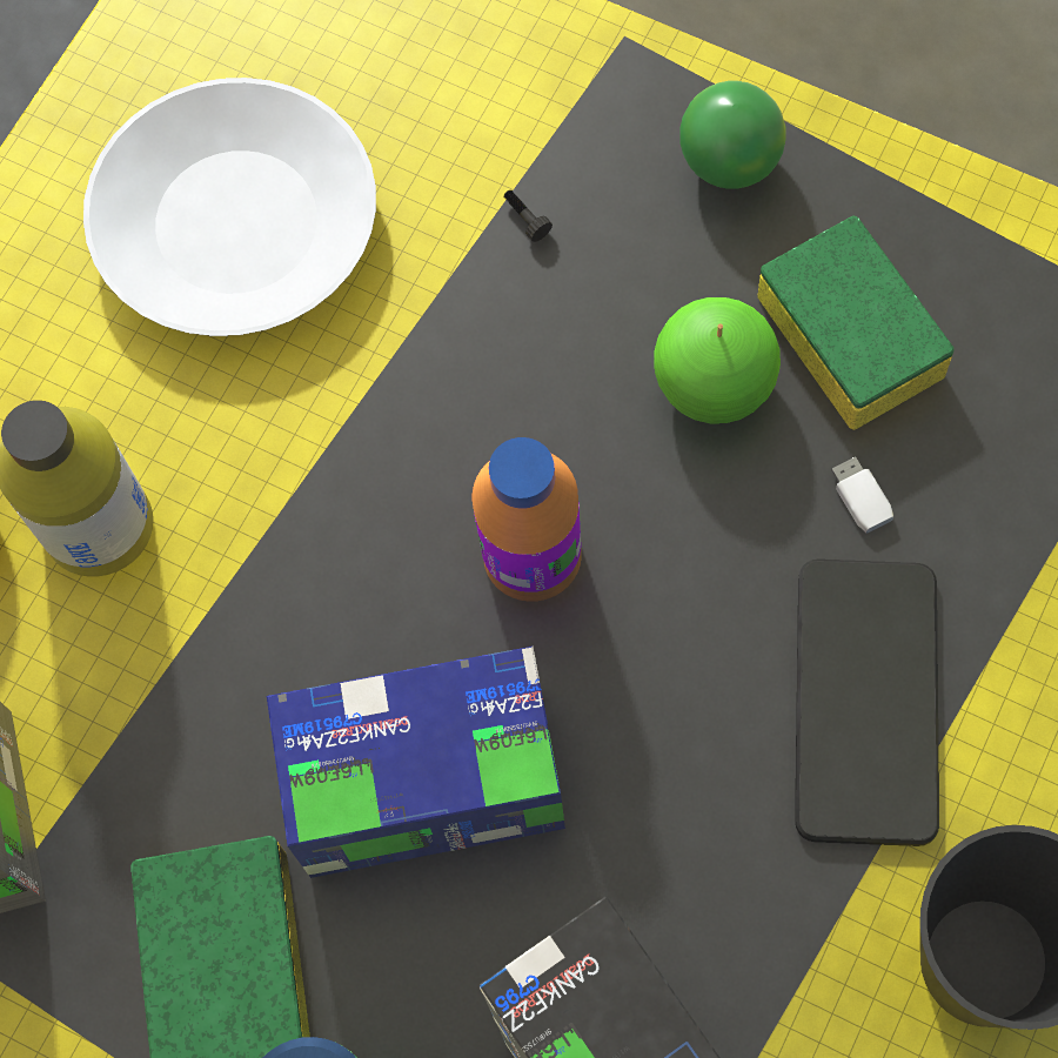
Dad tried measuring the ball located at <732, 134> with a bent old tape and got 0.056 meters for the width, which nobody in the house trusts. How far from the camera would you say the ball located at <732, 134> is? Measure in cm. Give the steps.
Actual size ≈ 5.6 cm
Edge pixels: (680, 135), (785, 135)
Size in the image = 785 - 680 = 105 px
Focal length ≈ 2090 px
Depth = focal length × actual size / size in the image = 2090 × 5.6 / 105 = 111.5 cm
